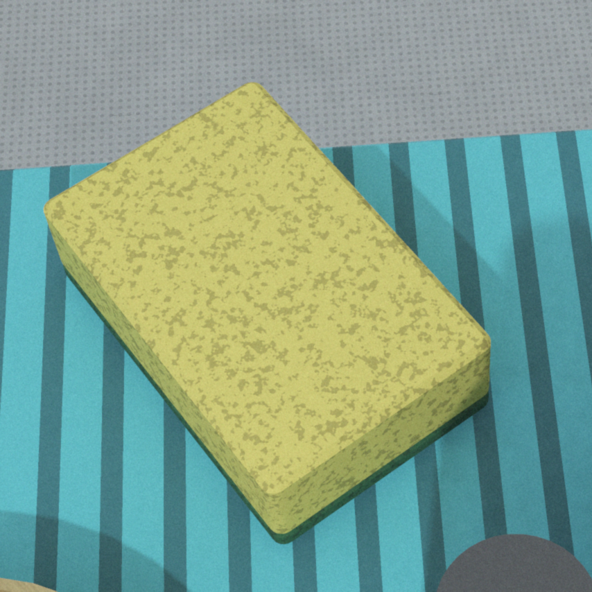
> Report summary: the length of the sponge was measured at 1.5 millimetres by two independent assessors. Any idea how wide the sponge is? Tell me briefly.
Close to 78 millimetres.
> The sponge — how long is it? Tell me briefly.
It looks closer to 115 millimetres, so I'd double-check that 1.5 millimetres.
